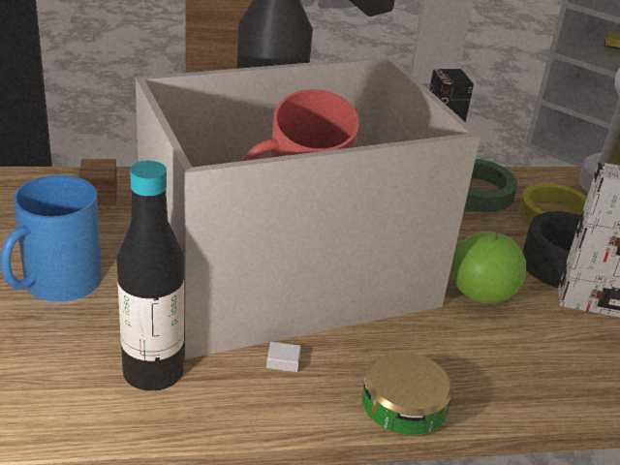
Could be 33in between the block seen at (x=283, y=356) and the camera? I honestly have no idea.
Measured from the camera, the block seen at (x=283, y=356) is 33.9in away.
